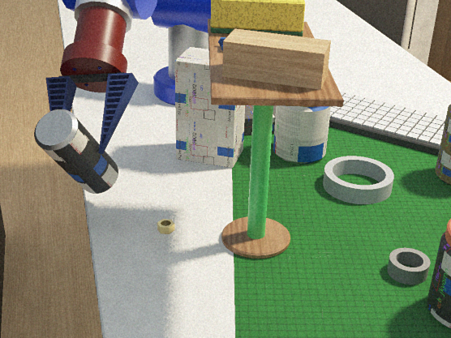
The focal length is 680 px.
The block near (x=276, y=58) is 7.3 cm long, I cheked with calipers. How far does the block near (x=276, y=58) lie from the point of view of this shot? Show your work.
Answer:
Actual span ≈ 7.3 cm (from the question)
Opposite edges: (223, 52), (328, 65)
Apparent span = √((328 − 223)² + (65 − 52)²) = 106 px
Distance from the camera = focal length × actual span ÷ apparent span = 680 × 7.3 ÷ 106 = 46.8 cm
